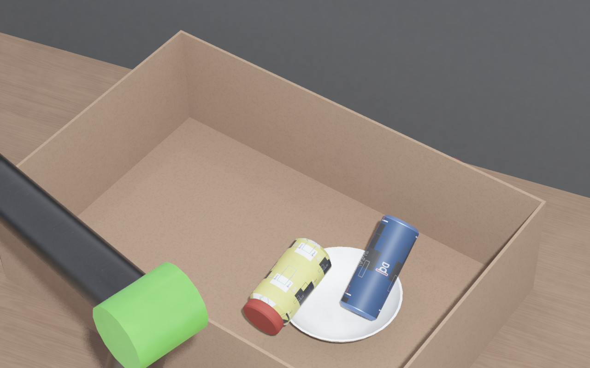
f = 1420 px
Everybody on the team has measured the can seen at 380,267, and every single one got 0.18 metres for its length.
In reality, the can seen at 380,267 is 0.07 metres wide.
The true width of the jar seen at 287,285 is 0.08 metres.
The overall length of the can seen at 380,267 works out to 0.18 metres.
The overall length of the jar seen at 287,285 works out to 0.18 metres.
